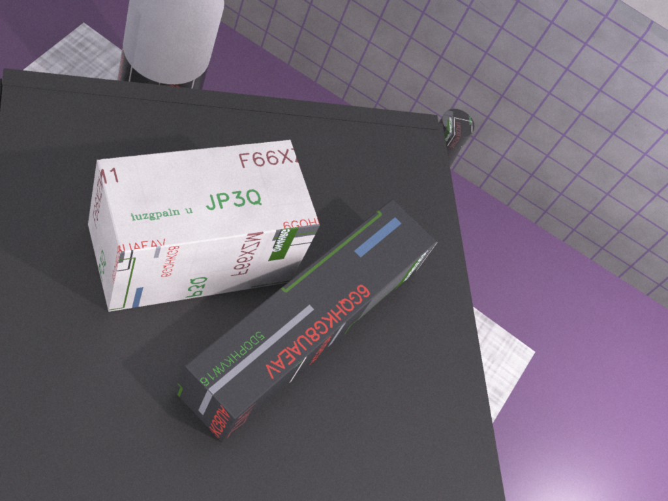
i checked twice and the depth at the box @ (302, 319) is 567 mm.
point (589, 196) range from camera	1275 mm
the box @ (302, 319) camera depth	567 mm
